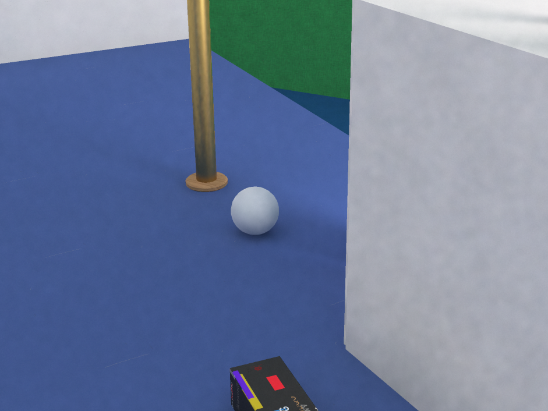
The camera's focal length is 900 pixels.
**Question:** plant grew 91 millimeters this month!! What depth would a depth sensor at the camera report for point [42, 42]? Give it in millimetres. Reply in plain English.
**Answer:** It's about 1753 millimeters away.

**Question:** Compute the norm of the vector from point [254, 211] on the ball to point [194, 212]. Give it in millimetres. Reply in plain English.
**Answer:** They're about 120 millimeters apart.

